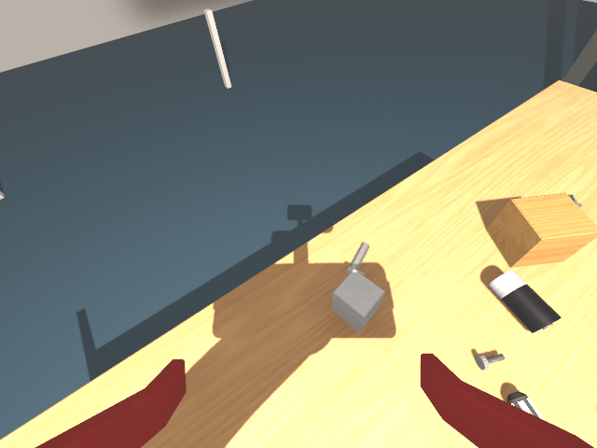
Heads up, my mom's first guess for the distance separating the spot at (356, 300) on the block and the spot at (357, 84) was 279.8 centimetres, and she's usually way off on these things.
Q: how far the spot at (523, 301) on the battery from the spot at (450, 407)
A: 20 centimetres
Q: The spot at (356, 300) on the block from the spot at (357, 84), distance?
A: 240.3 centimetres
